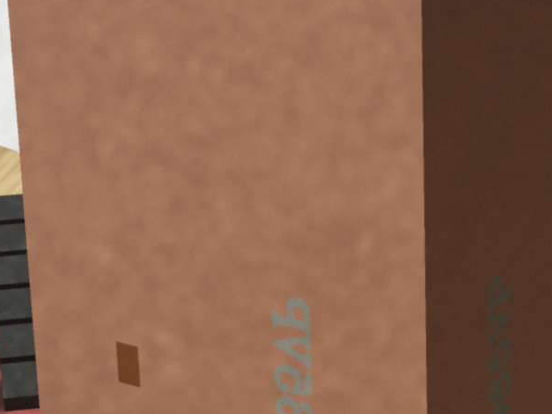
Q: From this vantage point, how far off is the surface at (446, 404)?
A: 33.3 centimetres
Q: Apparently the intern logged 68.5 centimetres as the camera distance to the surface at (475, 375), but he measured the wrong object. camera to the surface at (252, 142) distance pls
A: 33 centimetres
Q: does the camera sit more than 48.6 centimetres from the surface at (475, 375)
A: No
